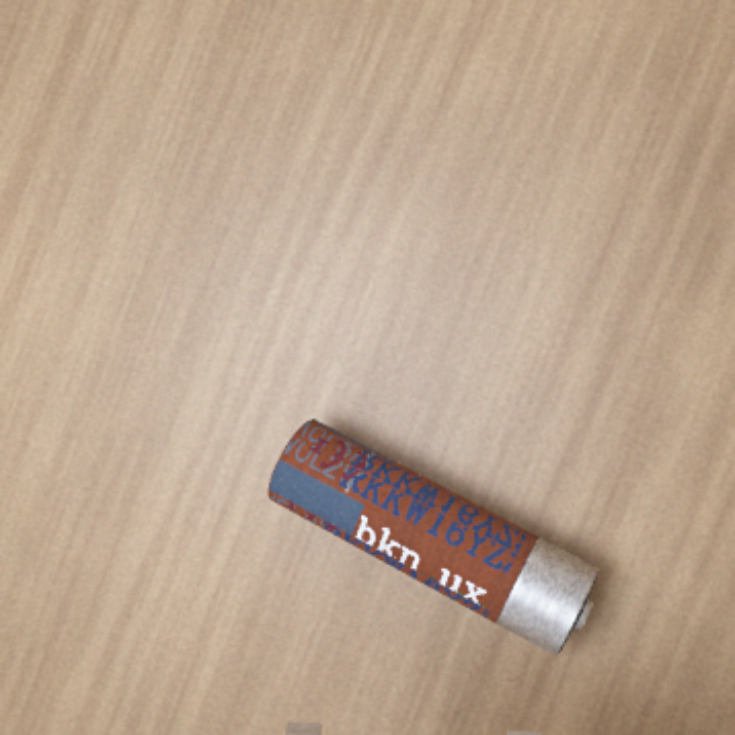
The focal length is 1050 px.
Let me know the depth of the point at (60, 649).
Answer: 18.6 cm
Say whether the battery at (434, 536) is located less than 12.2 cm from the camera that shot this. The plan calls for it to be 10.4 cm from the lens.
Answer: no
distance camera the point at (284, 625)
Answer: 17.6 cm
